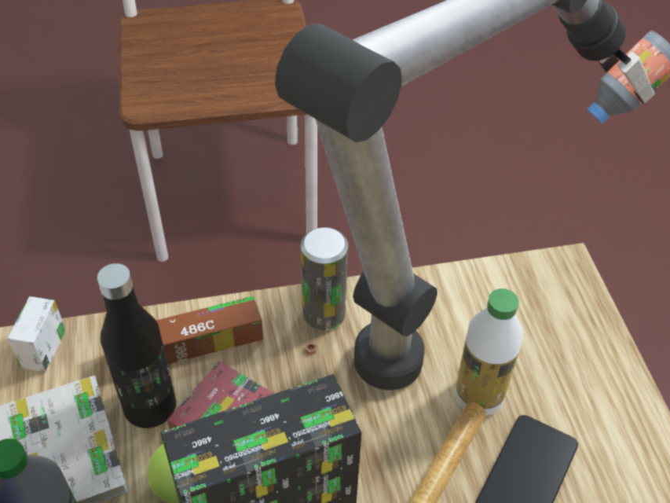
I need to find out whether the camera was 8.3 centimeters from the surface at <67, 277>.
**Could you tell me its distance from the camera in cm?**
215.4 cm

